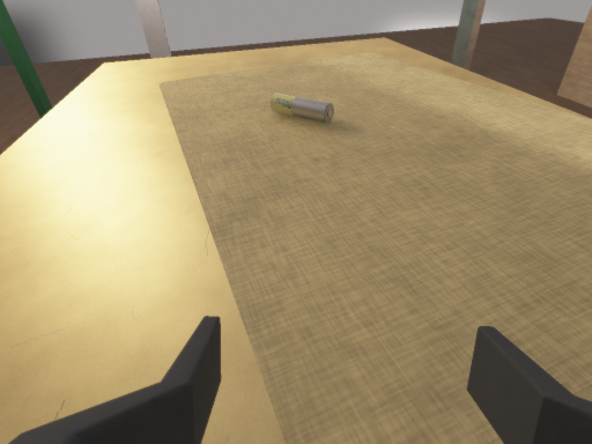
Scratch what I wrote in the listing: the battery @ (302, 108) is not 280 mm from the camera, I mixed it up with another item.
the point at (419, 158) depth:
260 mm
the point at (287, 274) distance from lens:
170 mm
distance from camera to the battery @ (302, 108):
327 mm
